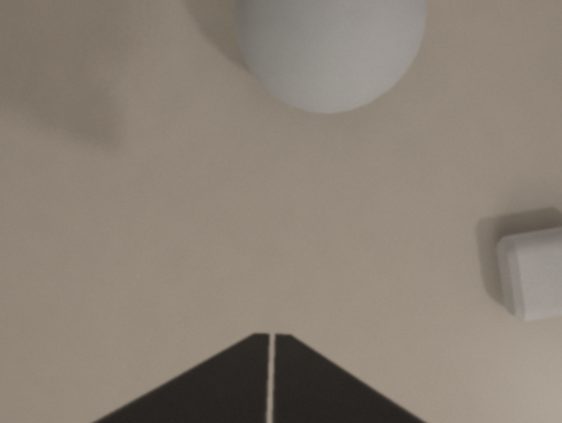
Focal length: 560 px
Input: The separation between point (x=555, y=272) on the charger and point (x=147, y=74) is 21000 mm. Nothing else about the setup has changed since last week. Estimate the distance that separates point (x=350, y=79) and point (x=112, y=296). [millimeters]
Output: Approx. 139 mm
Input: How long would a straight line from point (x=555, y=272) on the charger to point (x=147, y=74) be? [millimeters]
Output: It looks closer to 182 mm, so I'd double-check that 21000 mm.
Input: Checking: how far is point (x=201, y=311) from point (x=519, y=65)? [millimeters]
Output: Approx. 168 mm
